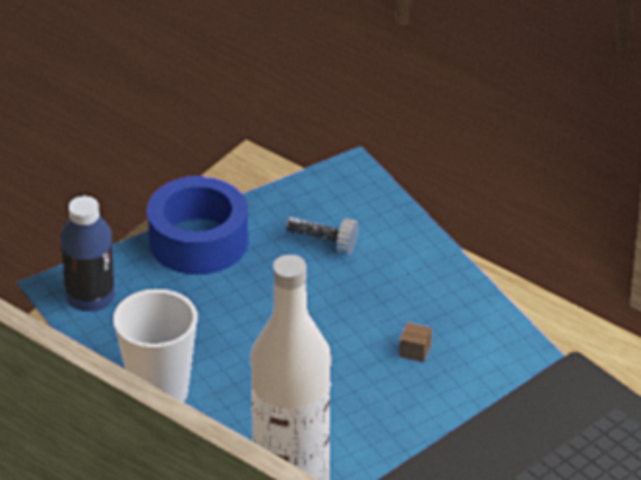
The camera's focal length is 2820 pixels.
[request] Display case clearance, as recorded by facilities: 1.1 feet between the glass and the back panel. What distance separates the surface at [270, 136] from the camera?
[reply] approximately 15.3 feet
